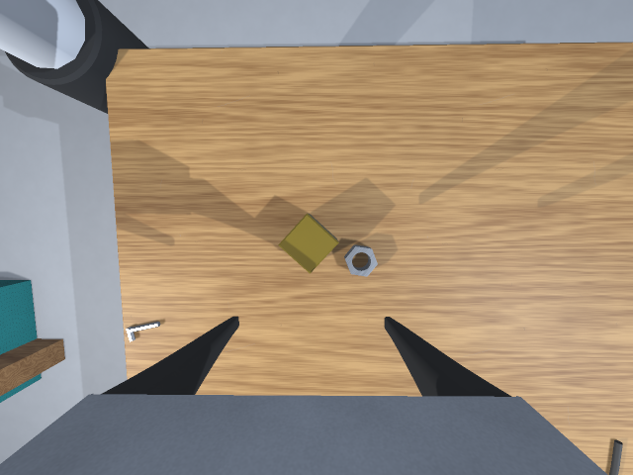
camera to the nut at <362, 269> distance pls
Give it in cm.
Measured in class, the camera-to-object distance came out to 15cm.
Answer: 15cm.
